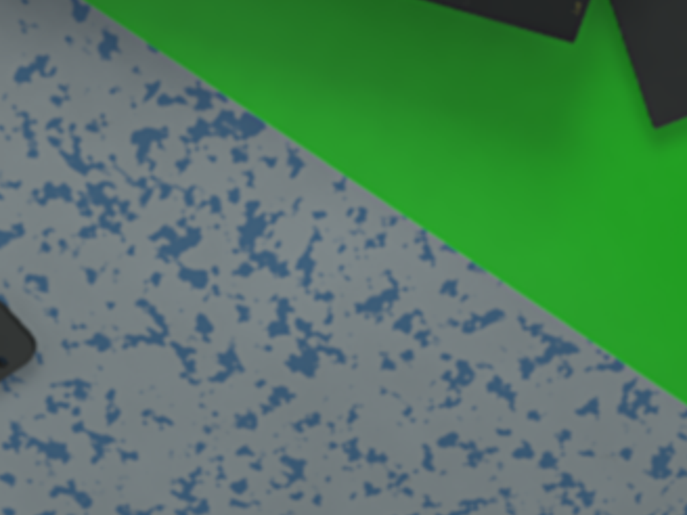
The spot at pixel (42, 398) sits 31.1 cm from the camera.
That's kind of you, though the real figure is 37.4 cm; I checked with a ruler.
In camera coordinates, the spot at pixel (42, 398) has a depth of 37.4 cm.
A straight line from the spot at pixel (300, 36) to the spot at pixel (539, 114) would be 8.1 cm long.
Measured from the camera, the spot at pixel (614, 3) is 30.3 cm away.
